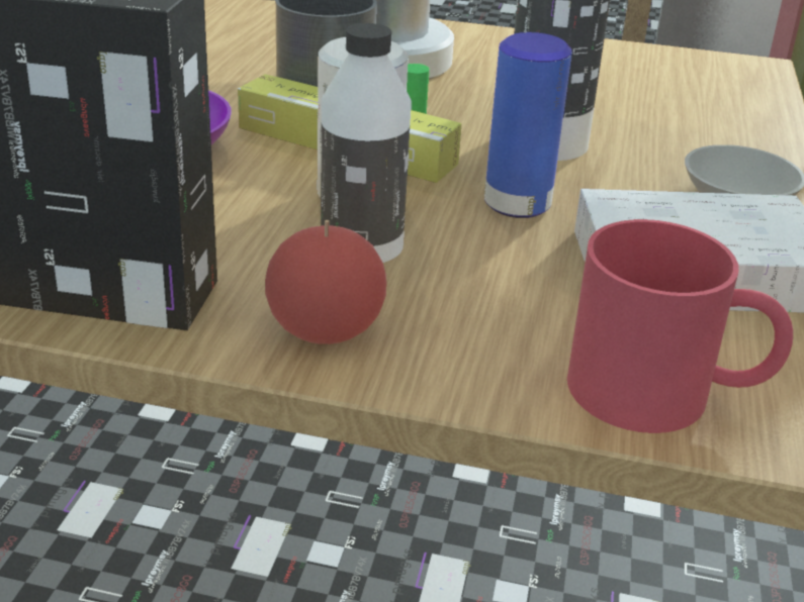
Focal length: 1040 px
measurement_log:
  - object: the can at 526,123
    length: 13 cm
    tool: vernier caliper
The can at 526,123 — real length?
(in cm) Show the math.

True size = 13.0 cm (from the question)
Answer: 13.0 cm
